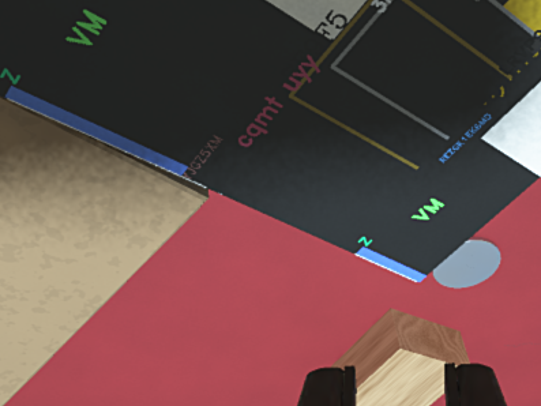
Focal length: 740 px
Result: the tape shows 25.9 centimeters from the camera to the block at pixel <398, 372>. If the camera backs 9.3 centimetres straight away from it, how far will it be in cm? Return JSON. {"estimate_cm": 35.2}
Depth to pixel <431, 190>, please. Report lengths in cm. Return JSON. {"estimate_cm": 17.5}
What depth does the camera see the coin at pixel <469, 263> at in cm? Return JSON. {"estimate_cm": 24.6}
